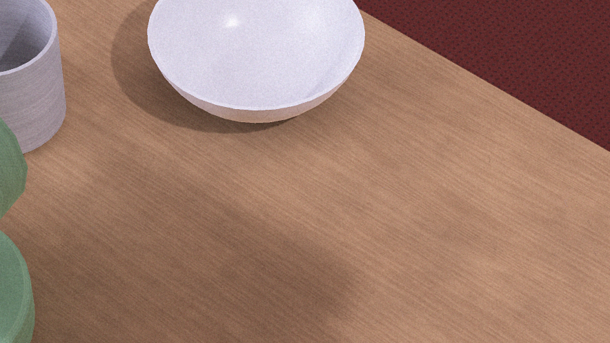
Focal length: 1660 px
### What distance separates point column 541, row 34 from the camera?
Seen from the camera, point column 541, row 34 lies at a depth of 90.8 in.

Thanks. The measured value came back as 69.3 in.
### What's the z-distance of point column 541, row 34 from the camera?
Point column 541, row 34 is at a depth of 69.3 in.

